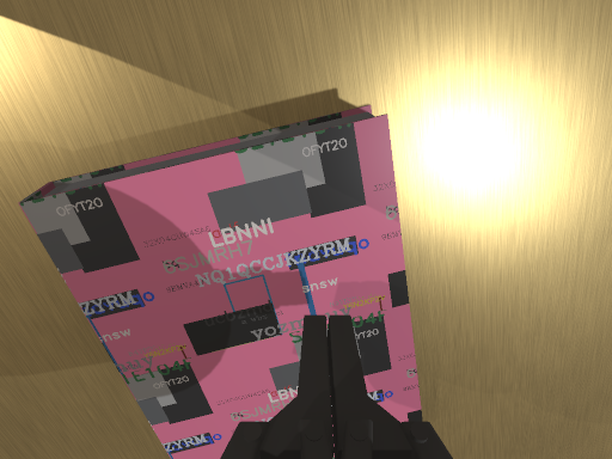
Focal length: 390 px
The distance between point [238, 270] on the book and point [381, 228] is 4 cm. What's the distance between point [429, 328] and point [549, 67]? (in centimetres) 9
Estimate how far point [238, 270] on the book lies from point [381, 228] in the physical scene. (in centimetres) 4
